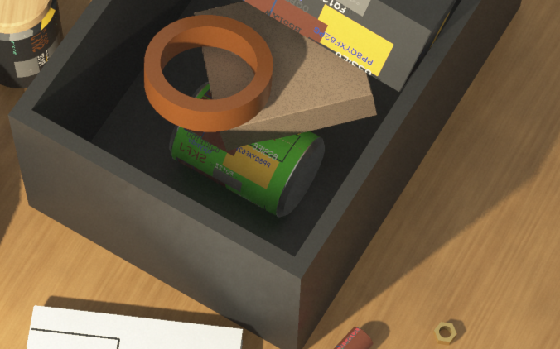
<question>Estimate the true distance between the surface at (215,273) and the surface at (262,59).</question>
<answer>About 0.6 feet.</answer>
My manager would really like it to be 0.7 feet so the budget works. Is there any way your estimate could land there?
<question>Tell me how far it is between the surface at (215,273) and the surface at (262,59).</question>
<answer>About 0.6 feet.</answer>
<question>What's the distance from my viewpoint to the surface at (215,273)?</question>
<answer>About 5.5 feet.</answer>
